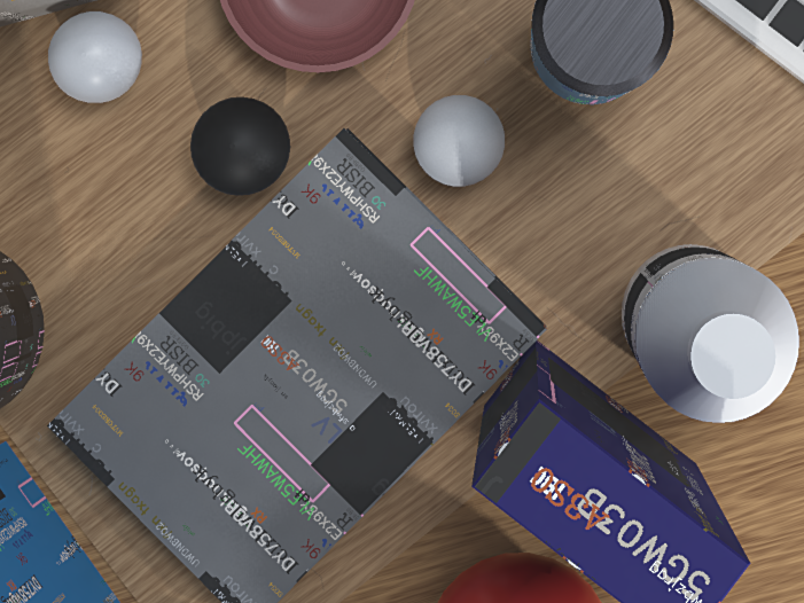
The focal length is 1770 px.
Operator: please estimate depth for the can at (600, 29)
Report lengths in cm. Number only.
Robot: 65.4
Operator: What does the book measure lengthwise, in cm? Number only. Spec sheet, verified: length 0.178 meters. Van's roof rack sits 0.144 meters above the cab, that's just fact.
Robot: 17.8
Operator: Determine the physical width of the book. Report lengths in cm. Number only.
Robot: 12.1
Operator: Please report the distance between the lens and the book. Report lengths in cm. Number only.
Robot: 74.7
